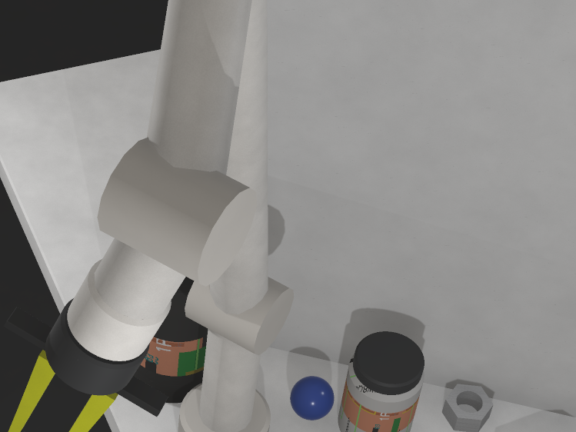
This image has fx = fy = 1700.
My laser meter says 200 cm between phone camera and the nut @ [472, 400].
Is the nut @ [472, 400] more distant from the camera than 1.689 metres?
yes

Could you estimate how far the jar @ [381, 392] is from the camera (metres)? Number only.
1.861

